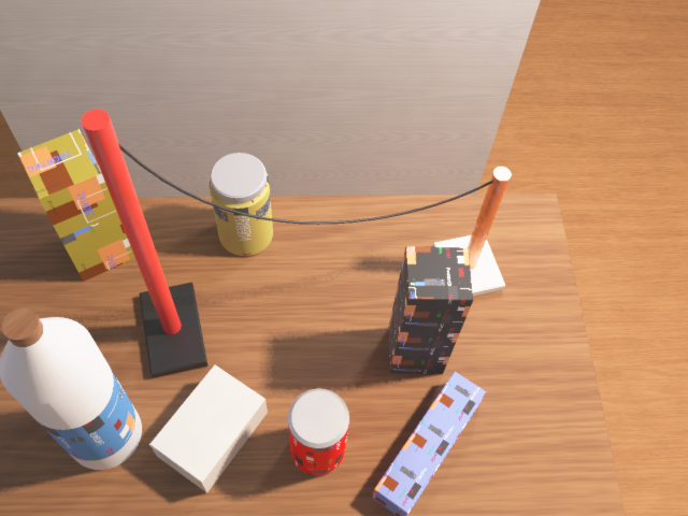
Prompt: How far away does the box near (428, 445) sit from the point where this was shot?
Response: Approx. 34.8 inches.

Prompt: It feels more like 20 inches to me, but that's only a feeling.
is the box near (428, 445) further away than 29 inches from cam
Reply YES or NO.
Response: YES.

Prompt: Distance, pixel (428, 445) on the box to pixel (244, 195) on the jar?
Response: Approx. 14.6 inches.

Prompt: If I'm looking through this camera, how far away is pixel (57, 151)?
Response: Approx. 34.8 inches.

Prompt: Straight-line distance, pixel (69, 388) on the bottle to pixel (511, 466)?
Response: Approx. 20.5 inches.

